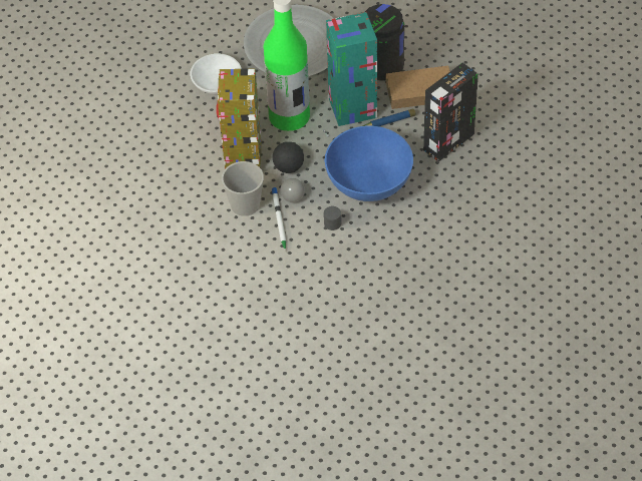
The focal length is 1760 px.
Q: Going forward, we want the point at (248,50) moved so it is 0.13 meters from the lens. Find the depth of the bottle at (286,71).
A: Approx. 3.09 meters.
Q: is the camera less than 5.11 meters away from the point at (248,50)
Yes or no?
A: Yes.
